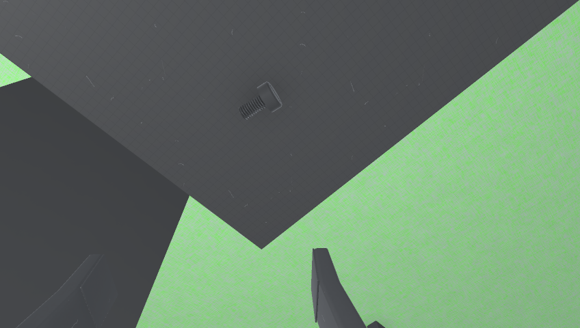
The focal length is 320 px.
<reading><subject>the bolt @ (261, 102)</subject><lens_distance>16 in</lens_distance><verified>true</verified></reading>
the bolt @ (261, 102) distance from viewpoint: 16 in
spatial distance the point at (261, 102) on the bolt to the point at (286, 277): 53.8 in
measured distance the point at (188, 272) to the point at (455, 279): 53.9 in
